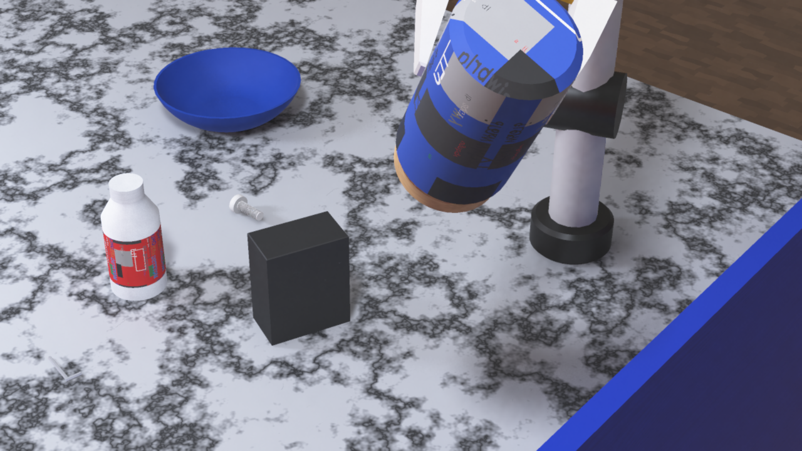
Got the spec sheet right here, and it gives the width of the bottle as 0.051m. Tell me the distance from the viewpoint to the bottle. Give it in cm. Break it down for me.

Physical span ≈ 5.1 cm (from the question)
Edge pixels: (104, 241), (161, 232)
Apparent span = √((161 − 104)² + (241 − 232)²) = 58 px
Focal length ≈ 1310 px
Depth = focal length × physical span ÷ apparent span = 1310 × 5.1 ÷ 58 = 115.2 cm
